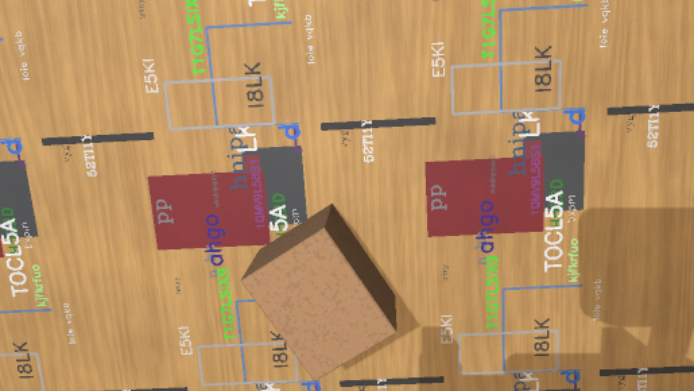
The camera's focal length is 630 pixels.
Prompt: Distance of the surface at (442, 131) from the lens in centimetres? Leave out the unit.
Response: 35

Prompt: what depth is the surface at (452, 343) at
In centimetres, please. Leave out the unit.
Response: 38

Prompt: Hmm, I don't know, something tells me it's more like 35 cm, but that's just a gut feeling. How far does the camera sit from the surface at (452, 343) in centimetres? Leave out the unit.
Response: 38

